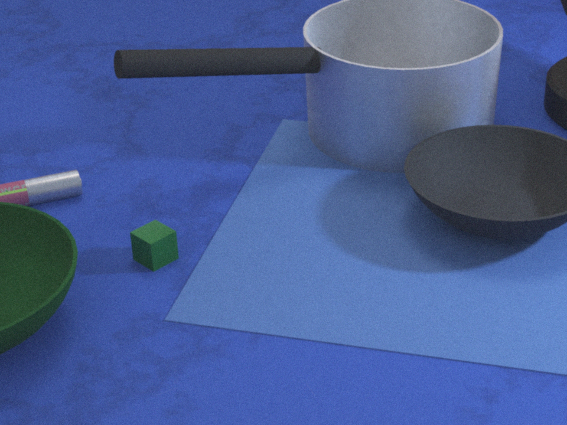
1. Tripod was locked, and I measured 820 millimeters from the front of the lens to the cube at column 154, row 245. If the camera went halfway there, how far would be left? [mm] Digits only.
410
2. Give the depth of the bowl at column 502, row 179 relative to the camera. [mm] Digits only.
914
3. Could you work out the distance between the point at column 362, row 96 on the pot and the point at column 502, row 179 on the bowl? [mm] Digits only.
133
